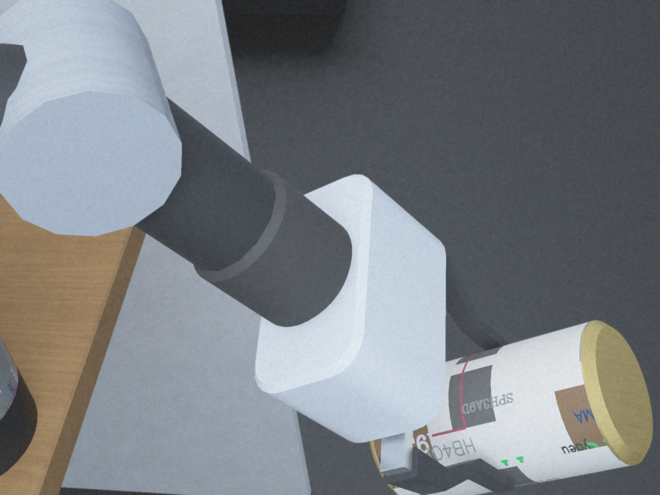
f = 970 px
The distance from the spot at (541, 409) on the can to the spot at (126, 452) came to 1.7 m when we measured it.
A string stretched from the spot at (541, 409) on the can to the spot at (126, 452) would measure 1.7 m.
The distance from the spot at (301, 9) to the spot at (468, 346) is 1.648 m.
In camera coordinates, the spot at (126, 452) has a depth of 2.151 m.
